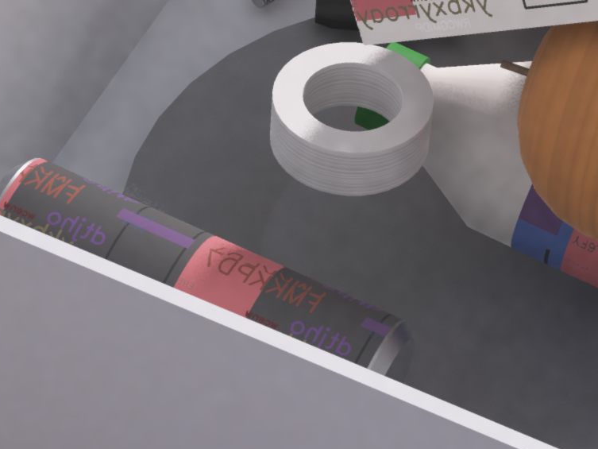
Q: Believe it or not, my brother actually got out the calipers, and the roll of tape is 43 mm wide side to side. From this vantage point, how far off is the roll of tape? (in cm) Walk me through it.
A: True size ≈ 4.3 cm (from the question)
Edges: (272, 110), (430, 127)
Apparent size = √((430 − 272)² + (127 − 110)²) = 159 px
Focal length ≈ 3150 px
Depth = focal length × true size / apparent size = 3150 × 4.3 / 159 = 85.2 cm
